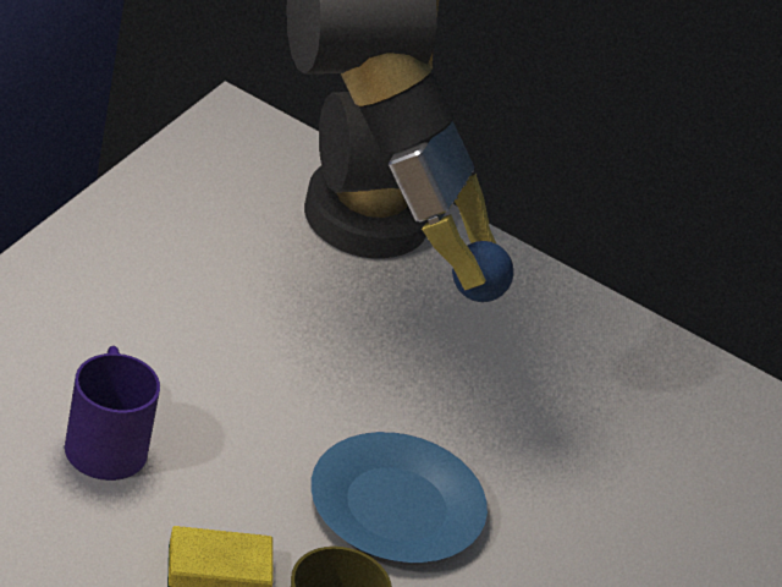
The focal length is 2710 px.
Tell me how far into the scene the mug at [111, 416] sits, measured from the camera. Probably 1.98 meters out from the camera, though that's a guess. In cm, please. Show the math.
True size ≈ 11.4 cm
Edges: (100, 478), (122, 354)
Size in pixels = √((122 - 100)² + (478 - 354)²) = 126 px
Distance from the camera = focal length · true size / size in pixels = 2710 · 11.4 / 126 = 245.2 cm
